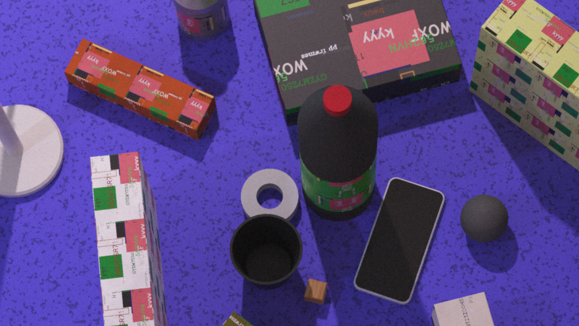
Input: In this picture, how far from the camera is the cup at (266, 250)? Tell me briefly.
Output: Seen from the camera, the cup at (266, 250) lies at a depth of 7 feet.
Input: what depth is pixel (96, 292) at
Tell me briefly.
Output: The z-distance from the camera to pixel (96, 292) is 7 feet.
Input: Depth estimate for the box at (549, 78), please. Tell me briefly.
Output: The depth of the box at (549, 78) is 6.5 feet.
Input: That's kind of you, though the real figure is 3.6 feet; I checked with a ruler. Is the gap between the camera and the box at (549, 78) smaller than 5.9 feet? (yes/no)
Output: Yes
